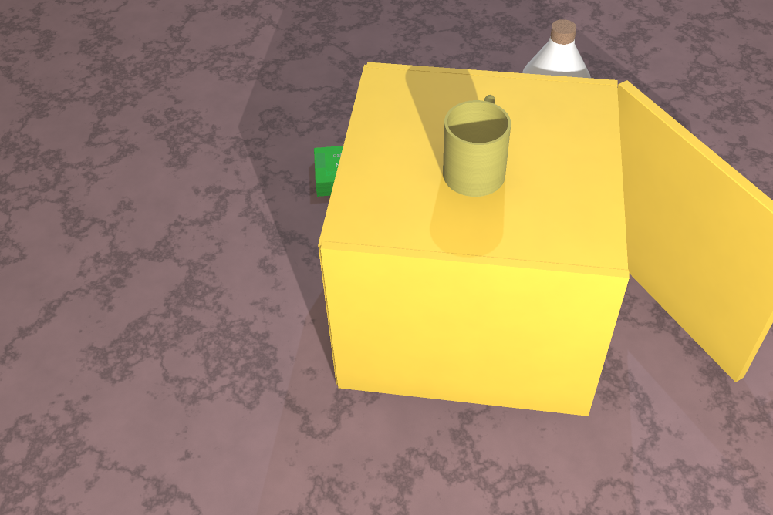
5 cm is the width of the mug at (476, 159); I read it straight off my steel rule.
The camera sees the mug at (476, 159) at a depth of 67.3 cm.
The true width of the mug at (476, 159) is 5 cm.
